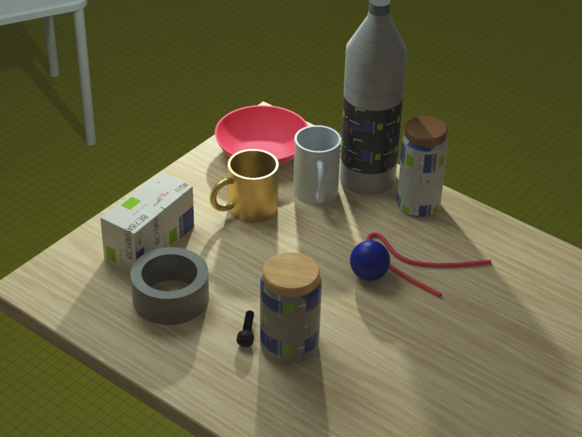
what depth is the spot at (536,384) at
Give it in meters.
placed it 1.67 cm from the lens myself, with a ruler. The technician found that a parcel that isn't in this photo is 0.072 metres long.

1.67 cm can't be right. It looks like about 1.67 metres.

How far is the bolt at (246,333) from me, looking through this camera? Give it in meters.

roughly 1.7 metres

